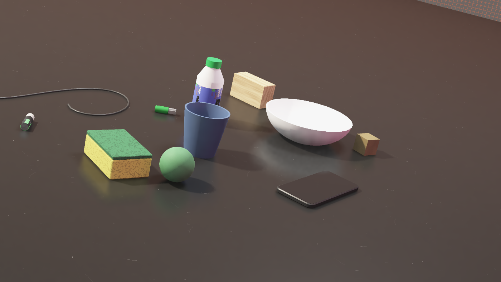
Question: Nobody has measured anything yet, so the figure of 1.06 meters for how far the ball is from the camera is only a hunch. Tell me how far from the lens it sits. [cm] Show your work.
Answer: Real size ≈ 5.6 cm
Opposite edges: (159, 164), (194, 164)
Apparent size = 194 − 159 = 35 px
Focal length ≈ 820 px
Depth = focal length × real size / apparent size = 820 × 5.6 / 35 = 131.2 cm
